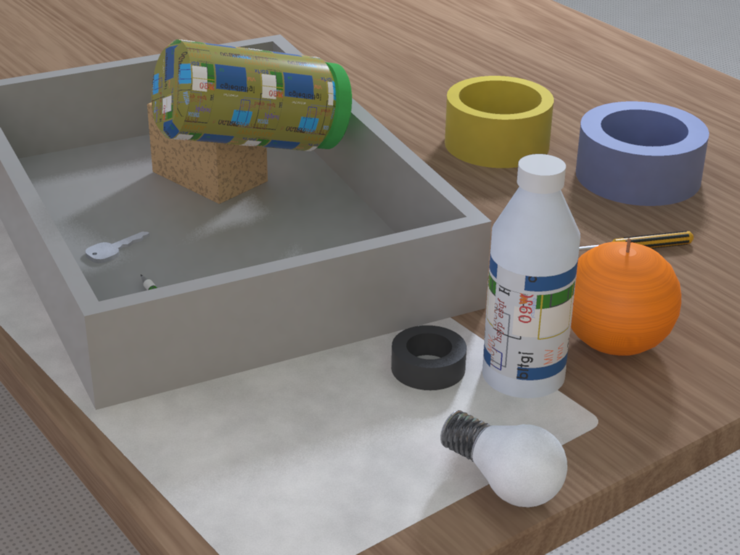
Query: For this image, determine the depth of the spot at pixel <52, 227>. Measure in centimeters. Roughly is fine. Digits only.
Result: 95
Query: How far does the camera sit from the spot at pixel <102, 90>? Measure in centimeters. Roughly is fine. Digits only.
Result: 120
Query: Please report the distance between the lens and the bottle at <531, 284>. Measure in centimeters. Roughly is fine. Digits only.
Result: 86
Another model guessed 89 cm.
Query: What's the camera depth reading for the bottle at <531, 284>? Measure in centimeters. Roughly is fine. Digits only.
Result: 86
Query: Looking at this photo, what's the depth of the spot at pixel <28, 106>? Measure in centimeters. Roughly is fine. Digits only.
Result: 118
